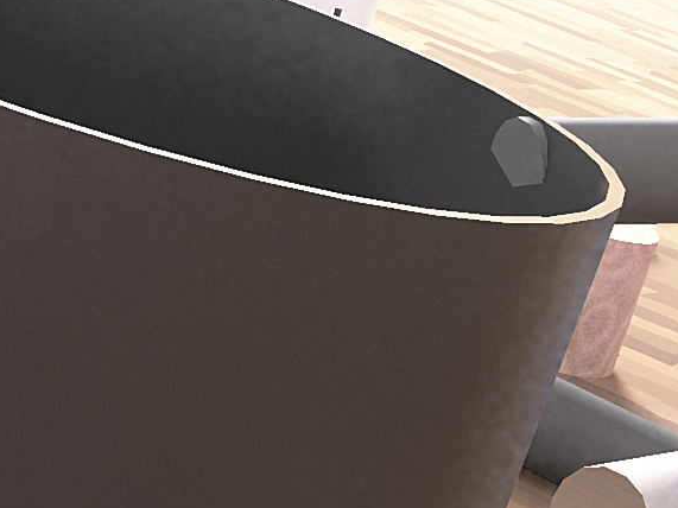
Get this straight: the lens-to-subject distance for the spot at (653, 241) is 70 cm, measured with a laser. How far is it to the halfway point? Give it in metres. 0.35 m
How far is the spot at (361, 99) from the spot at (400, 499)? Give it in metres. 0.115 m
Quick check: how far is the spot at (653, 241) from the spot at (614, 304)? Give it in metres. 0.017 m
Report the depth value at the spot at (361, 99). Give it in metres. 0.502 m
